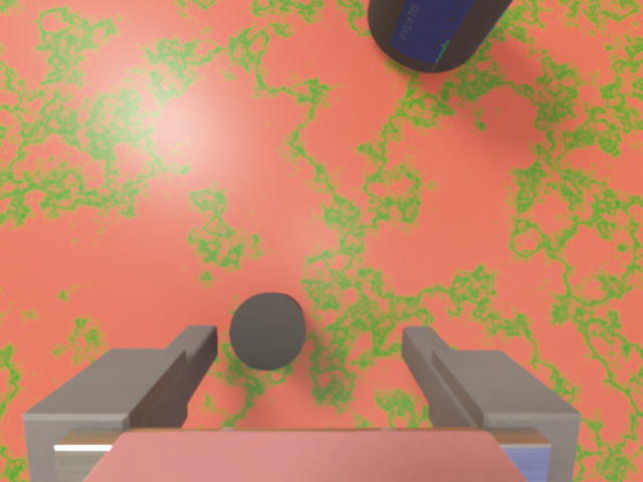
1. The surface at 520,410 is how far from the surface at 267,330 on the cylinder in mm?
78 millimetres.
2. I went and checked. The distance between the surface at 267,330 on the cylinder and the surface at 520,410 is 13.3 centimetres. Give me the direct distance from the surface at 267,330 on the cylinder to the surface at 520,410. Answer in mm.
133 millimetres.
